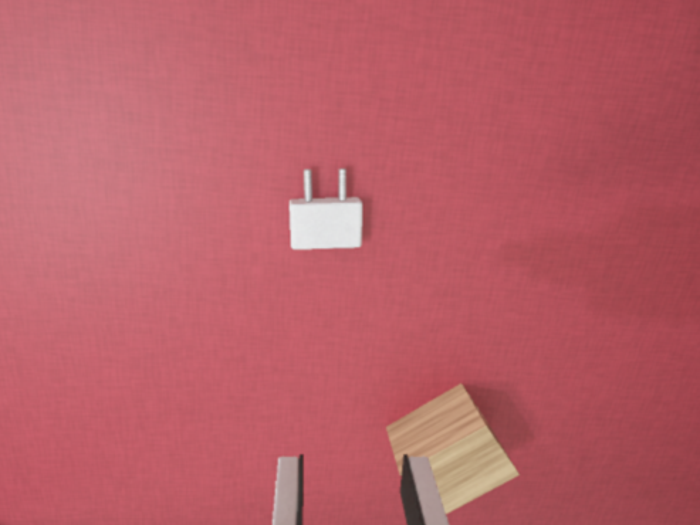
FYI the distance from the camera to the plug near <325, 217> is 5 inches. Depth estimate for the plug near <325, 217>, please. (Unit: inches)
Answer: 5
